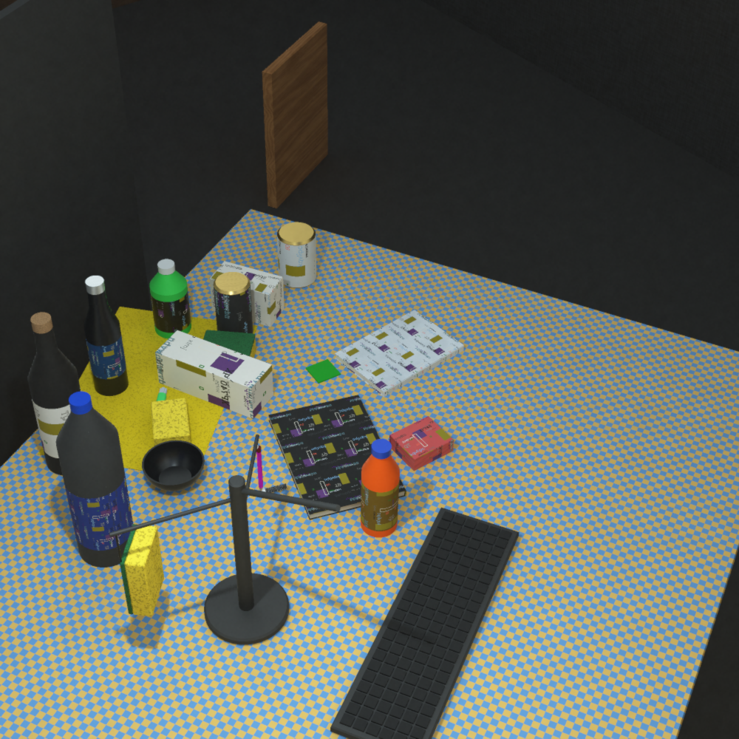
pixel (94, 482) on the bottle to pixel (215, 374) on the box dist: 0.4 m
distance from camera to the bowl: 2.04 m
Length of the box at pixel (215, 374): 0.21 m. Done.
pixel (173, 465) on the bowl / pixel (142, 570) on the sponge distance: 0.4 m
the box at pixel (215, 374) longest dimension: 0.21 m
